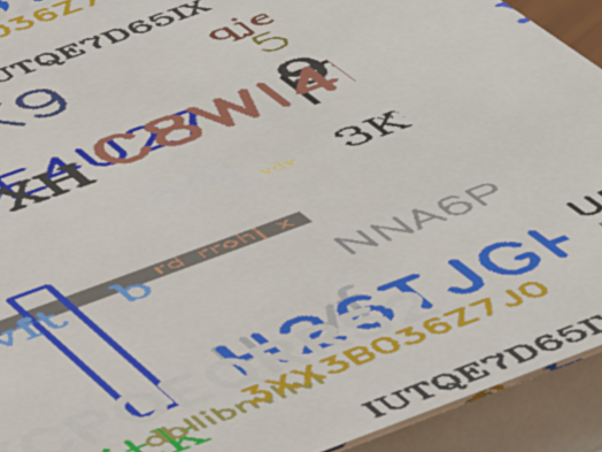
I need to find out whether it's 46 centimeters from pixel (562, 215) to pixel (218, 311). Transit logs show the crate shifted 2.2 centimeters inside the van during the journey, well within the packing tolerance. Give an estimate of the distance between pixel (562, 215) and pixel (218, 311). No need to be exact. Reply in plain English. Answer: Close to 5 centimeters.
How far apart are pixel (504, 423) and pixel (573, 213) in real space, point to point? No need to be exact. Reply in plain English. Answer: It comes to 4 centimeters.
